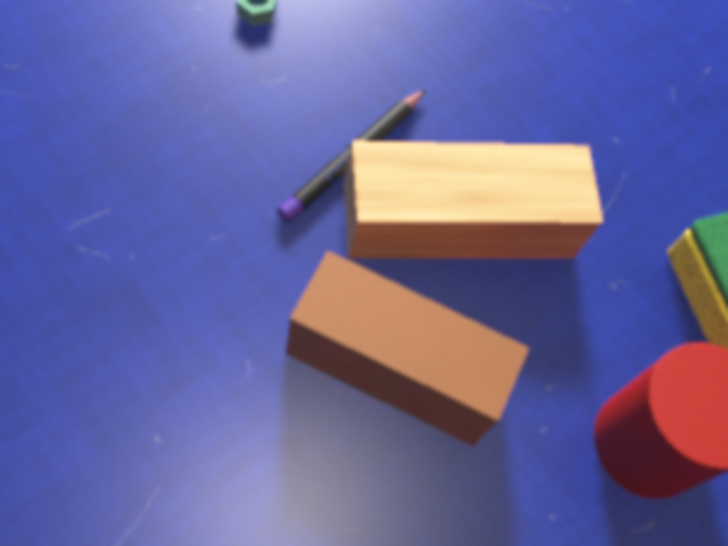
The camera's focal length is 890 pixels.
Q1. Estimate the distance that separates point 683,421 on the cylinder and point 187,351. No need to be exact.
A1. about 17 centimeters

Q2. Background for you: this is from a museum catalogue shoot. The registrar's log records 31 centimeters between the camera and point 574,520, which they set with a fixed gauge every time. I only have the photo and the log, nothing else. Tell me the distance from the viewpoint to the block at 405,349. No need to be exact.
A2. about 29 centimeters

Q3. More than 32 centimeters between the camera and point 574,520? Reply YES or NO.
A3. NO

